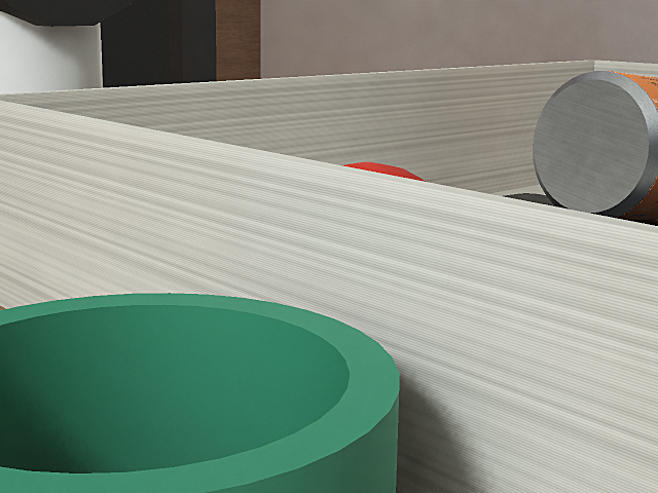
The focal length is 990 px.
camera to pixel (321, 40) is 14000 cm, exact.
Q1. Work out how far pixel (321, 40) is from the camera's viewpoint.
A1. I think there's been a mix-up: it looks like 343.8 cm, not 14000 cm.

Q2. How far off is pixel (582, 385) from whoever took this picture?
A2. 17.4 cm

